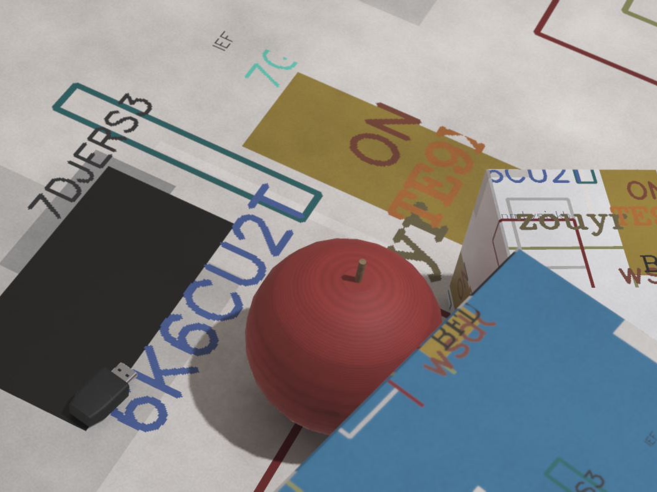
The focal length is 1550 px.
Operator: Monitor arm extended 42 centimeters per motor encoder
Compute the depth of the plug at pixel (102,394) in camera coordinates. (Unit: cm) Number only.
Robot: 55.3
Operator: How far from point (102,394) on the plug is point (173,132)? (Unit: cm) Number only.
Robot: 14.1
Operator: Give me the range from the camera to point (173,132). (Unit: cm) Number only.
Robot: 65.1
